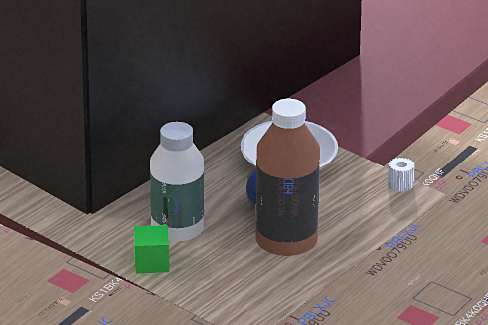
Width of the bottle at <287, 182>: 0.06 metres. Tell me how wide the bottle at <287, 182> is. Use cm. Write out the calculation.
True span ≈ 6.0 cm (given)
No estimate is needed, so the answer is 6.0 cm.
